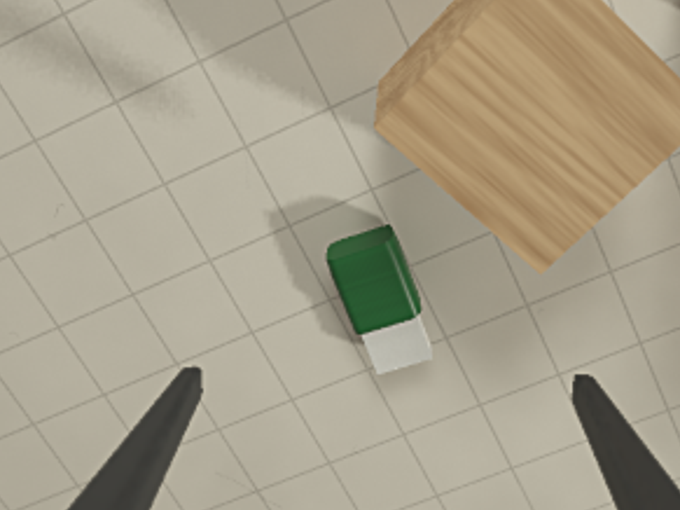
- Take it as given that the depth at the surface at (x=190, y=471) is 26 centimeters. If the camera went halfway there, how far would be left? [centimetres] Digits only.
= 13
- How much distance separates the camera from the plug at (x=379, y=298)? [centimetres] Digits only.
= 20.7
